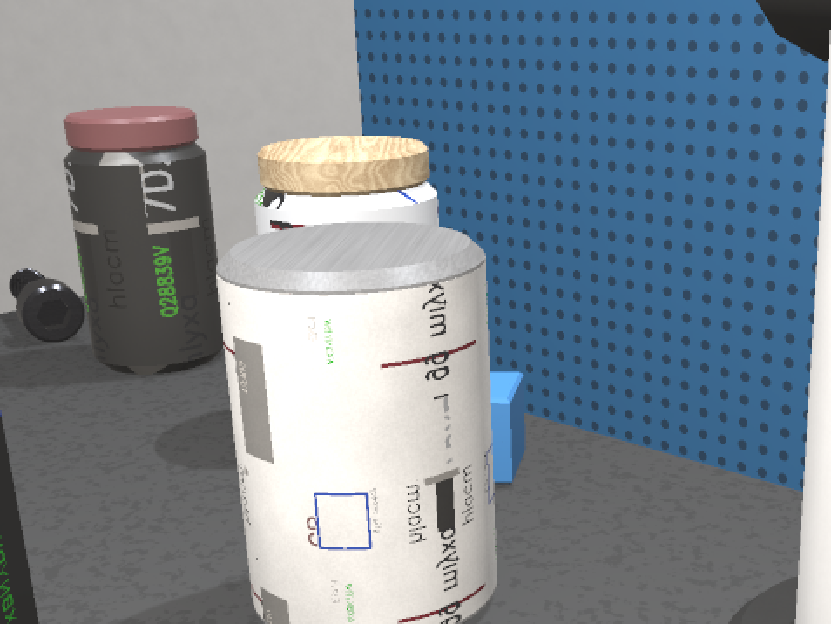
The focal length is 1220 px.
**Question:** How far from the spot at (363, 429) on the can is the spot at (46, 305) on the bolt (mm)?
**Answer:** 399

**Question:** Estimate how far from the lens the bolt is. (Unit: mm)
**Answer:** 645

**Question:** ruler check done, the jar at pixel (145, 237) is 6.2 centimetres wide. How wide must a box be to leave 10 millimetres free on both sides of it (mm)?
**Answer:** 82

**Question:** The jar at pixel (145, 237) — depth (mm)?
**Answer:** 563

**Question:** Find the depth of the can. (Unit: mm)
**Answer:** 319

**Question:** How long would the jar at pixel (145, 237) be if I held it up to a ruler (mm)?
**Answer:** 123

